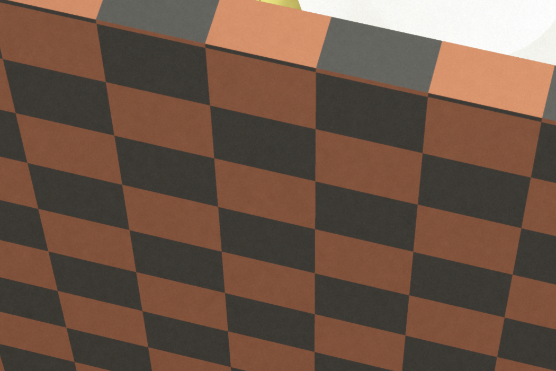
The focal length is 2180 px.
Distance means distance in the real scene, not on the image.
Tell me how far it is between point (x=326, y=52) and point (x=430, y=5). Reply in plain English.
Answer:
Straight line: 64.8 cm.
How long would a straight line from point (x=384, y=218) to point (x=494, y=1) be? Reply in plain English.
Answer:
About 58.7 cm.
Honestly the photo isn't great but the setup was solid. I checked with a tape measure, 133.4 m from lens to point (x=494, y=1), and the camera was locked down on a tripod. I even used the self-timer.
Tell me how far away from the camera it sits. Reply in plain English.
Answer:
It looks closer to 133.4 cm, so I'd double-check that 133.4 m.
